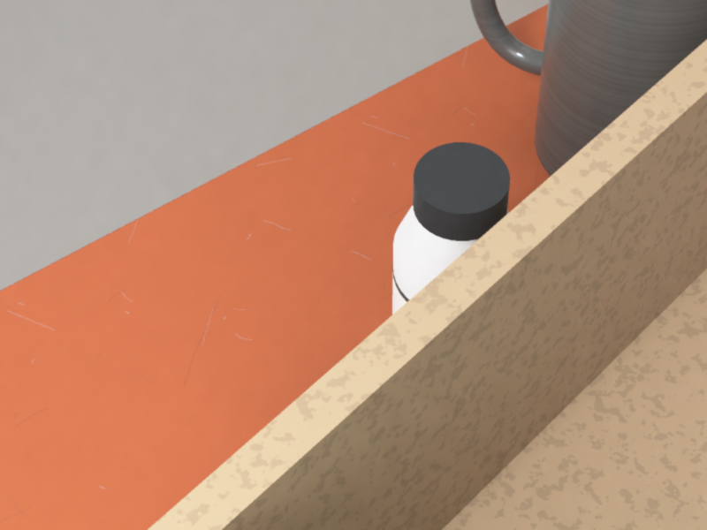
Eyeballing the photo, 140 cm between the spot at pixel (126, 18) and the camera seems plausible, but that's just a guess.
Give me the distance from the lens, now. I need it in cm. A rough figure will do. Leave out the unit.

170

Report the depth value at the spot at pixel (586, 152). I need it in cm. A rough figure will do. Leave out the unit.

49

